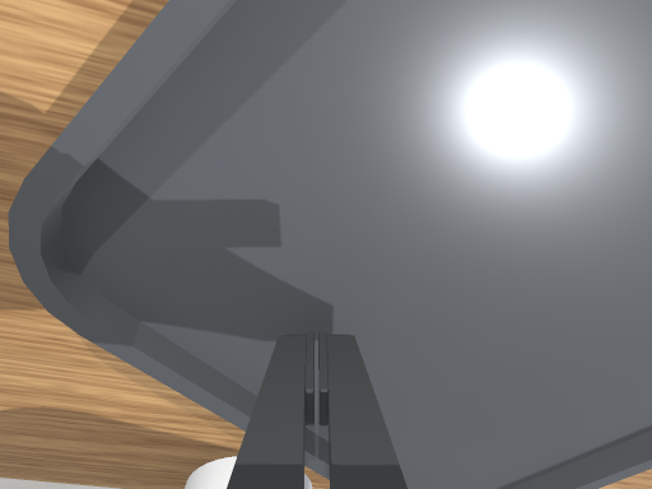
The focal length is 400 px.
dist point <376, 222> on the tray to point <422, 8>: 4cm
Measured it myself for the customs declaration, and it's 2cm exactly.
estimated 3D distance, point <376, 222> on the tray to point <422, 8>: 2cm
